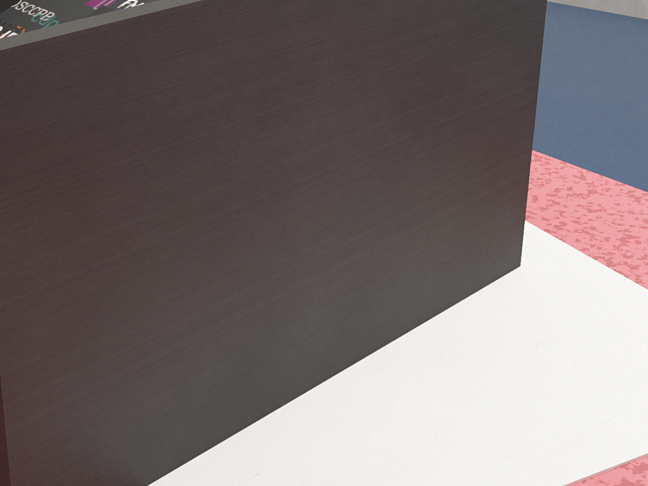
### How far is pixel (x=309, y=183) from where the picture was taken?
Approx. 48 centimetres.

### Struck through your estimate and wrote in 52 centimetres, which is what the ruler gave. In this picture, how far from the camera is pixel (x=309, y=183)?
52 centimetres.

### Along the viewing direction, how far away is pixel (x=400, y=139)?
Approx. 56 centimetres.

